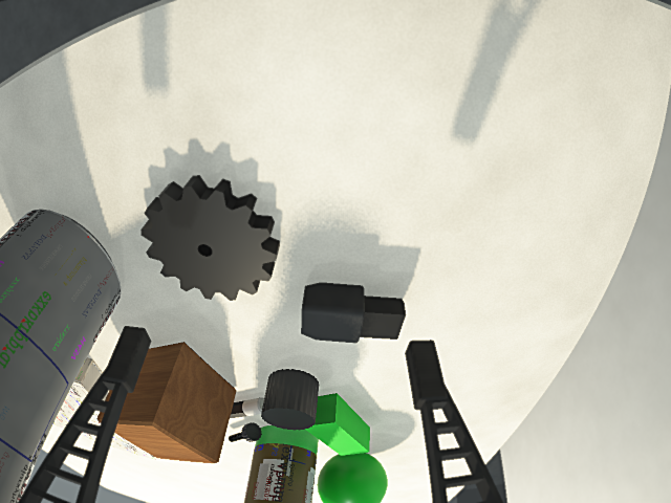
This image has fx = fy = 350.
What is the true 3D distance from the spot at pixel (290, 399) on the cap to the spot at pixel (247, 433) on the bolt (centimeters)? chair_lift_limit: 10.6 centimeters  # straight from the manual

8.8

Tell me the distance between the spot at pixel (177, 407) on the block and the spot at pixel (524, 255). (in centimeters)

17.1

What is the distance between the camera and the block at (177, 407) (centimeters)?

14.8

